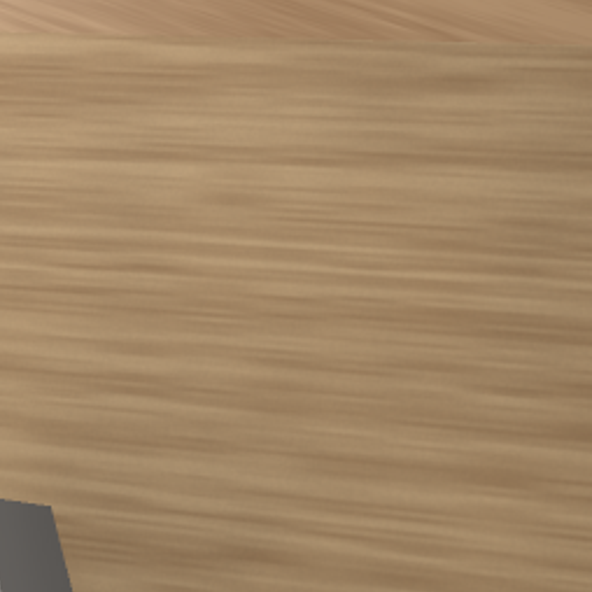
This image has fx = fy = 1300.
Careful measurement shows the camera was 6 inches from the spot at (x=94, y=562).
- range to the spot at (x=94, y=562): 6 inches
